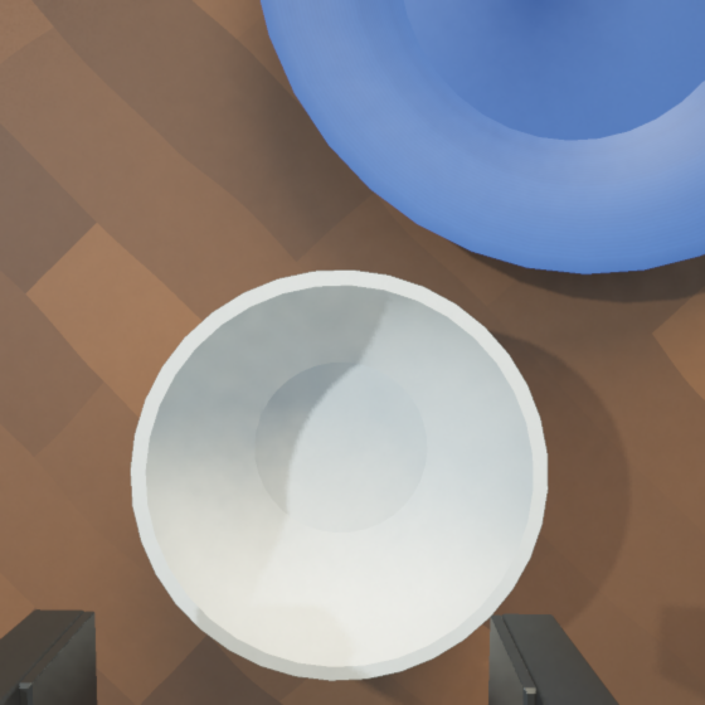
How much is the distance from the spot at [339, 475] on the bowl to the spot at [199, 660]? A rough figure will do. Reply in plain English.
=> My estimate is 0.07 meters.
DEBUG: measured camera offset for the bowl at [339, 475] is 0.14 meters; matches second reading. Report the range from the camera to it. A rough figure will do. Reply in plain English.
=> 0.14 meters, as you mentioned.
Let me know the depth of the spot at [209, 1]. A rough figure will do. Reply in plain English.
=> 0.14 meters from the camera.
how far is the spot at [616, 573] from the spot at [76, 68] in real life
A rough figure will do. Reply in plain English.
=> It comes to 0.19 meters.
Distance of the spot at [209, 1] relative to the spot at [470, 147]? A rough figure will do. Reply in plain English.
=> I get 0.08 meters.
